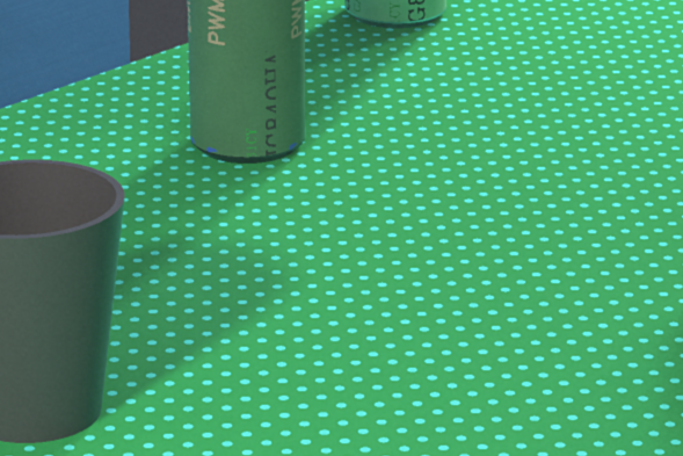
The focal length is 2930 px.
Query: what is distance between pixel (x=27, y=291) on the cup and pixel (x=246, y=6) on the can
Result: ~28.5 cm
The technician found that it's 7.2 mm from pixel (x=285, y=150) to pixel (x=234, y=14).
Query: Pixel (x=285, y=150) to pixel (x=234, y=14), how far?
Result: That 7.2 mm doesn't fit this picture. I'd estimate 7.2 cm.
